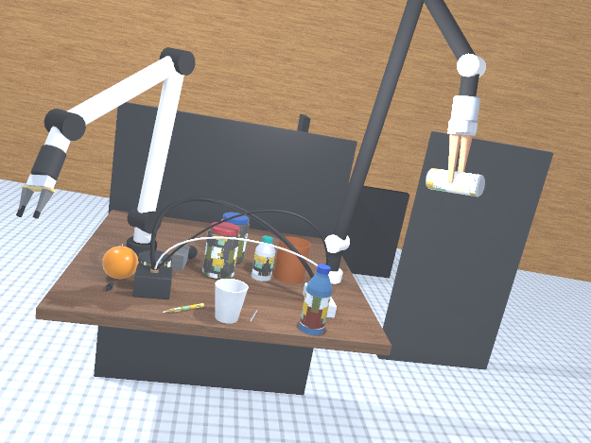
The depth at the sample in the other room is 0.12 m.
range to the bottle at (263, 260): 1.47 m
